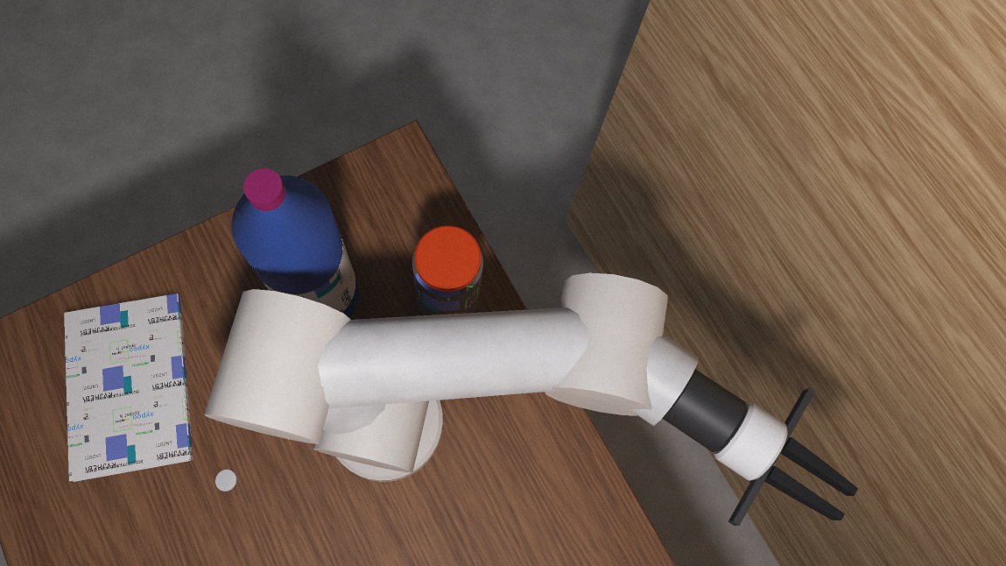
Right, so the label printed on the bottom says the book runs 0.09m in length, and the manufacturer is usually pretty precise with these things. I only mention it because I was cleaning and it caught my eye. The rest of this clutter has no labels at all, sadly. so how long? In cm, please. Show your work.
Physical span = 9.0 cm (as stated)
No estimate is needed, so the answer is 9.0 cm.
